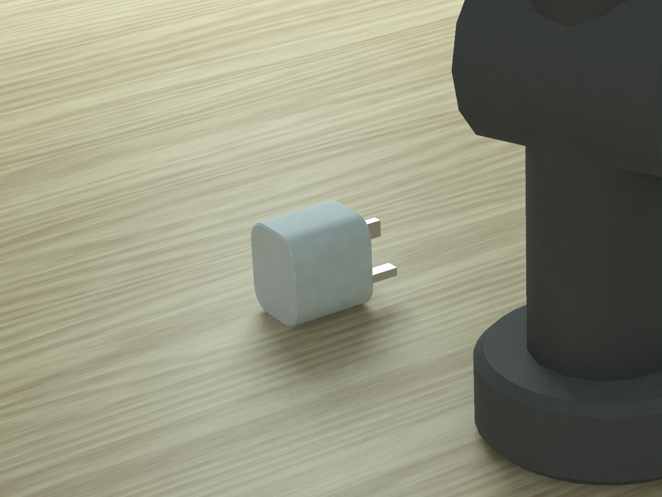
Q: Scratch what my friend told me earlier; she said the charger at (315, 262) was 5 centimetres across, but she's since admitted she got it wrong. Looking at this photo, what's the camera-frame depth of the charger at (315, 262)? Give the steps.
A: True size ≈ 5.6 cm
Edges: (254, 281), (370, 243)
Size in pixels = sqrt((370 - 254)^2 + (281 - 243)^2) = 122 px
Focal length ≈ 2030 px
Distance from the camera = focal length * true size / size in pixels = 2030 * 5.6 / 122 = 93.2 cm
